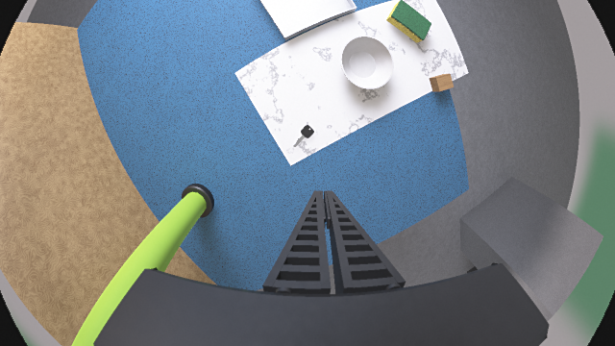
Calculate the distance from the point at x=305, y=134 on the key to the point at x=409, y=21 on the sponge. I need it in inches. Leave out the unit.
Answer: 13.8
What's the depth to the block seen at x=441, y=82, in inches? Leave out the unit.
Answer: 14.4
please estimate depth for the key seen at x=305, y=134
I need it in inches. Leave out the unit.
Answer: 16.8
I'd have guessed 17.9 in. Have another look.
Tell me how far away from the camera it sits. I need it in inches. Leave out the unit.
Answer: 16.8
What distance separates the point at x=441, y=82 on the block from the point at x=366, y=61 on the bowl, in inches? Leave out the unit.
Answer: 7.3
